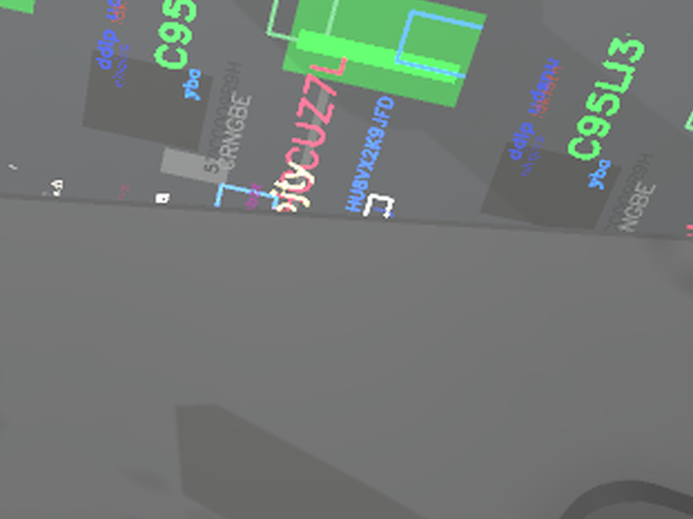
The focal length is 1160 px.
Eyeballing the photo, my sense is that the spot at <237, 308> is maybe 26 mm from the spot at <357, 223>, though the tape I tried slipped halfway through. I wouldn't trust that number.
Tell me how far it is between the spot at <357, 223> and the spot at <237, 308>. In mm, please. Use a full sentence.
As the crow flies, the spot at <357, 223> to the spot at <237, 308> is 19 mm.
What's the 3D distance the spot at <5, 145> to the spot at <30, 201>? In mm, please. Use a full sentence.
The vector from the spot at <5, 145> to the spot at <30, 201> has a length of 812 mm.
